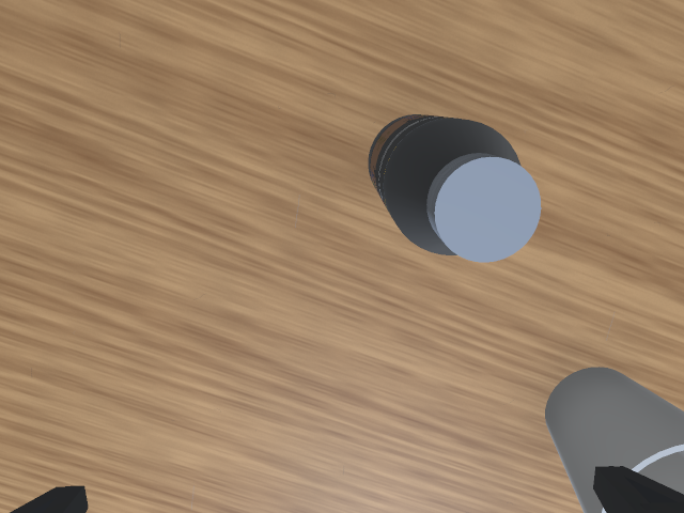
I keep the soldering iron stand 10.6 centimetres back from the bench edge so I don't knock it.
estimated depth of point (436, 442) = 33.3 centimetres.
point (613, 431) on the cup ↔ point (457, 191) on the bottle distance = 16.8 centimetres.
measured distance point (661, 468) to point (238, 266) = 24.9 centimetres.
